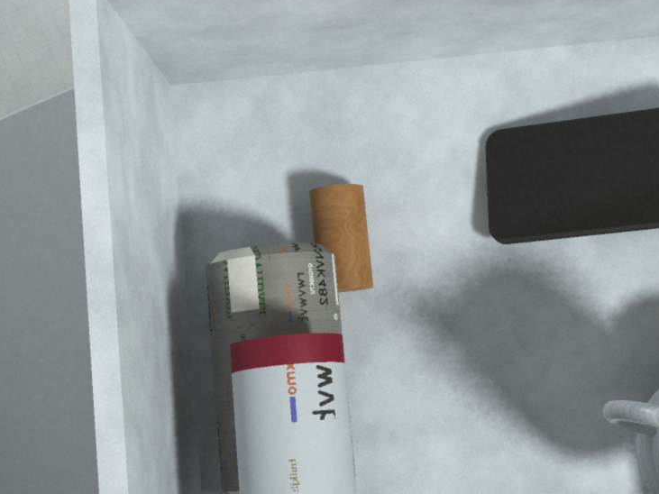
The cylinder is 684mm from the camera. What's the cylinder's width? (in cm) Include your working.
Depth = 68.4 cm, as given
Edges: (313, 241), (368, 235)
Span in pixels = √((368 − 313)² + (241 − 235)²) = 55 px
Focal length ≈ 1270 px
Real span = depth × span in pixels ÷ focal length = 68.4 × 55 ÷ 1270 = 3.0 cm
